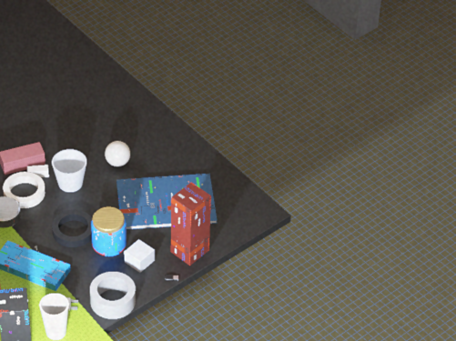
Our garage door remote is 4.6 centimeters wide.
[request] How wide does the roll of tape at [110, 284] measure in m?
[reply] Around 0.11 meters, I'd say.
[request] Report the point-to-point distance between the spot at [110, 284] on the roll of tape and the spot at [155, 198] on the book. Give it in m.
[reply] Around 0.32 meters.
